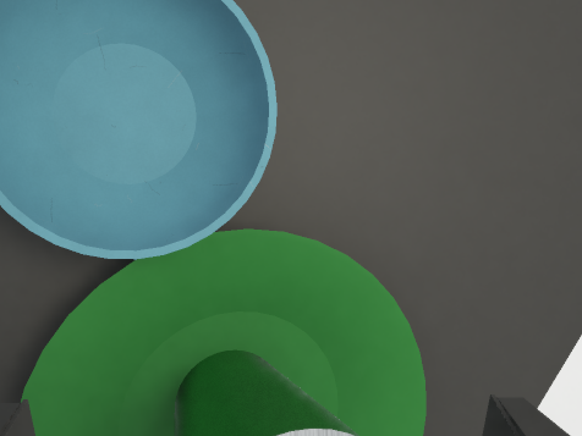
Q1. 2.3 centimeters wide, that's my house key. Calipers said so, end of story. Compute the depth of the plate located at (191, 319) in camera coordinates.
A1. 21.7 centimeters.

